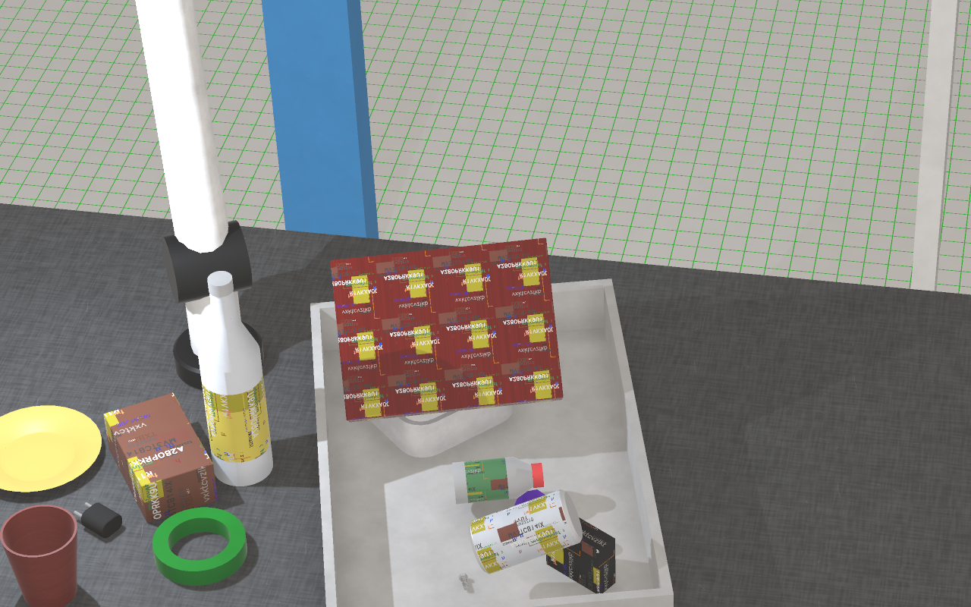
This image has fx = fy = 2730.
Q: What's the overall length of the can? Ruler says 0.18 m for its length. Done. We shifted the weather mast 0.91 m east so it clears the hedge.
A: 0.18 m.
